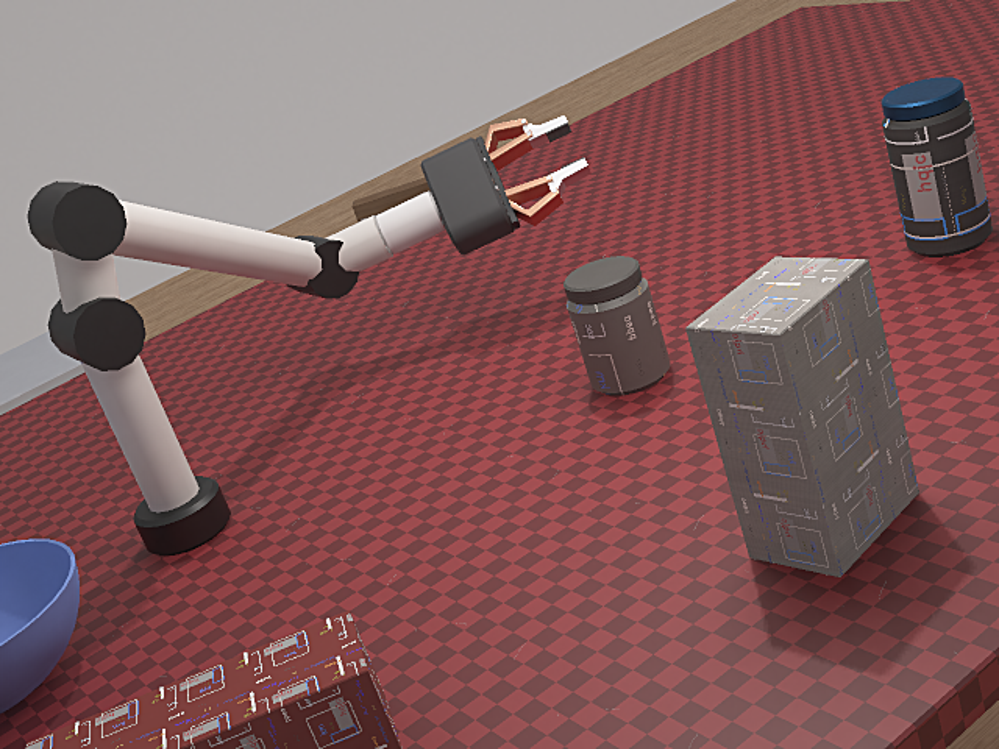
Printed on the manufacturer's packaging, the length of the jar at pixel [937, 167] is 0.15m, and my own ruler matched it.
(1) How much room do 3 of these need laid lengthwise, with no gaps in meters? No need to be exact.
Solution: 0.45m
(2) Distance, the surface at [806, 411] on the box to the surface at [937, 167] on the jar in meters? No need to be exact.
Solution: approx. 0.45m
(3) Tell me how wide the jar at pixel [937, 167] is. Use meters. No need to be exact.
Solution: approx. 0.07m
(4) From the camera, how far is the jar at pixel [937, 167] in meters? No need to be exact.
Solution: approx. 1.17m
